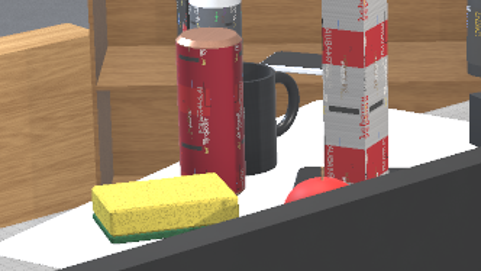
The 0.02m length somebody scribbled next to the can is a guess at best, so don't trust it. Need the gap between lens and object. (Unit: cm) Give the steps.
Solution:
Real span ~ 11.6 cm
Edges: (208, 27), (213, 171)
Span in the image = sqrt((213 - 208)**2 + (171 - 27)**2) = 144 px
Focal length ~ 2510 px
Distance from the camera = focal length * real span / span in the image = 2510 * 11.6 / 144 = 202.2 cm
